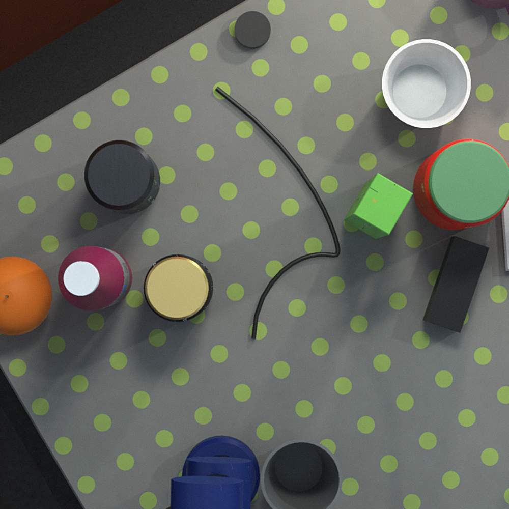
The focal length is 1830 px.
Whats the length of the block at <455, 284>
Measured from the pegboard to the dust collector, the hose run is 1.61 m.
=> I make the block at <455, 284> about 0.09 m.
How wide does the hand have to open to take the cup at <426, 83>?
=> Close to 0.08 m.
